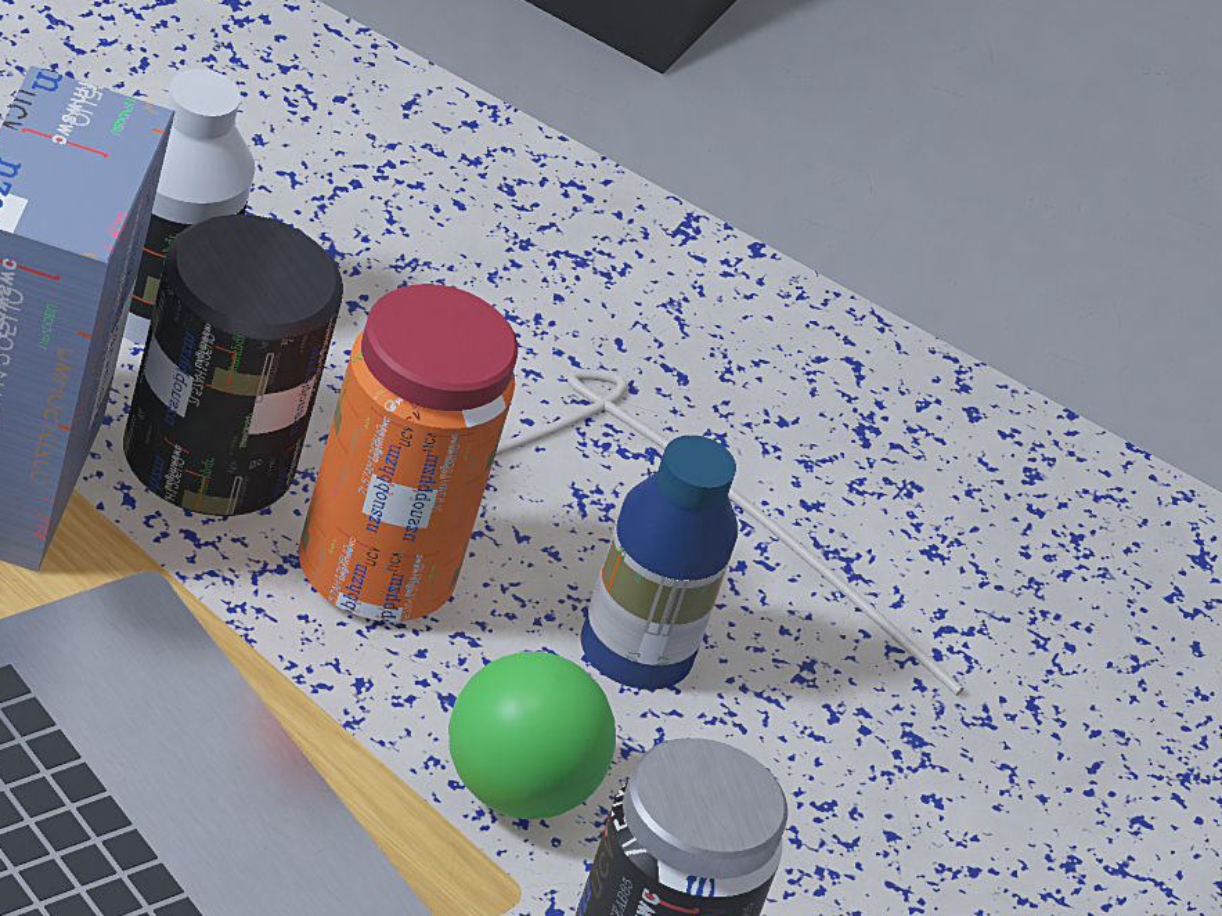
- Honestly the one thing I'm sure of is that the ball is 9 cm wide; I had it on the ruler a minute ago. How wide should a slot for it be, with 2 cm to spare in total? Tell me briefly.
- Going by the figure you gave, it's 11 cm.
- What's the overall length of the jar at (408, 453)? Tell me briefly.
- The true length of the jar at (408, 453), not its pixel size, is 20 cm.
